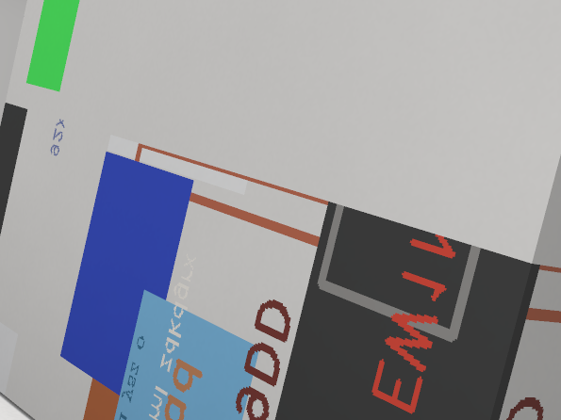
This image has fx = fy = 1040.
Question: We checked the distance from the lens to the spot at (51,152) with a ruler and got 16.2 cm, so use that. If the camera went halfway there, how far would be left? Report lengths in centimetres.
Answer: 8.1 centimeters.

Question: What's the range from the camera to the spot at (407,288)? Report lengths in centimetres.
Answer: 10.6 centimeters.

